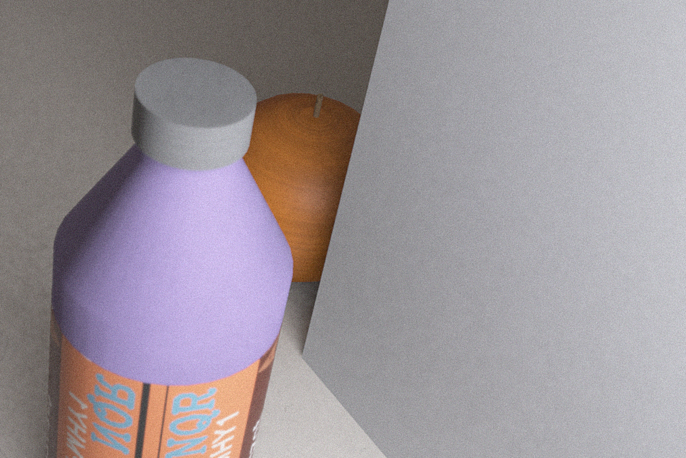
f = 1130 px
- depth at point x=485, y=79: 331 millimetres
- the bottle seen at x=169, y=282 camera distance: 286 millimetres
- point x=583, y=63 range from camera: 300 millimetres
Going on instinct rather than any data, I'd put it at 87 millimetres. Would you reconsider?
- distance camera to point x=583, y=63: 300 millimetres
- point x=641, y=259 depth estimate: 302 millimetres
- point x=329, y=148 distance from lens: 450 millimetres
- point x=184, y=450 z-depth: 320 millimetres
